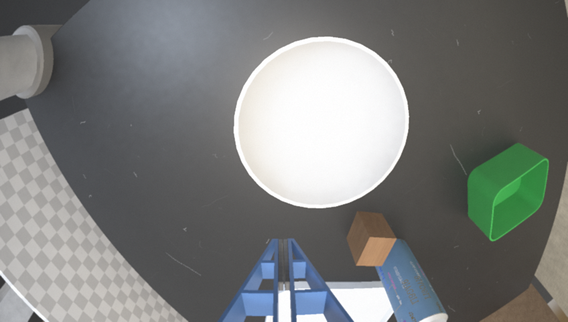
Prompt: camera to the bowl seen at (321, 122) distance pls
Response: 24.8cm

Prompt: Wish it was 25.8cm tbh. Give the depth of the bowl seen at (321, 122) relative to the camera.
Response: 24.8cm

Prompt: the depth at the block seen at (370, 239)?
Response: 25.4cm

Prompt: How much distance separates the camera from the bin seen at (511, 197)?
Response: 30.1cm

